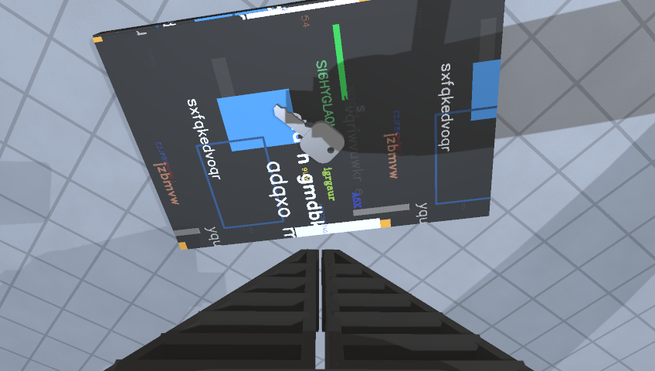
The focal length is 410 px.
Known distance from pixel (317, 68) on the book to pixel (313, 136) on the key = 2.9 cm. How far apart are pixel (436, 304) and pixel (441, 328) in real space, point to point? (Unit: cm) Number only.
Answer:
18.9
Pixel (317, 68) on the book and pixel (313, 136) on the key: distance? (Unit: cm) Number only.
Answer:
2.9
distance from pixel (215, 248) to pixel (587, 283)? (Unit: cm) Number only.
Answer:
21.3
